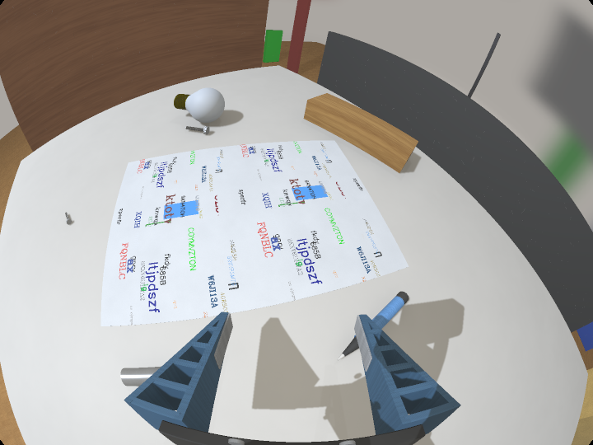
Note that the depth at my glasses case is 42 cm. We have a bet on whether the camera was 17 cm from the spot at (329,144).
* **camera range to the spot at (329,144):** 31.5 cm.
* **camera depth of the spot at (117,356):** 12 cm.
